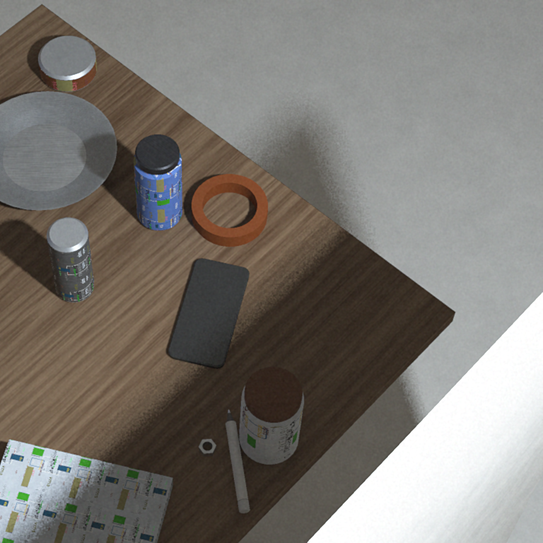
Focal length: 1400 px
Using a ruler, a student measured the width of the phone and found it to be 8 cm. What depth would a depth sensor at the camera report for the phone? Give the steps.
Actual size = 8.0 cm (from the question)
Endpoints: (182, 305), (236, 320)
Apparent size = √((236 − 182)² + (320 − 305)²) = 56 px
Depth = focal length × actual size / apparent size = 1400 × 8.0 / 56 = 200.0 cm
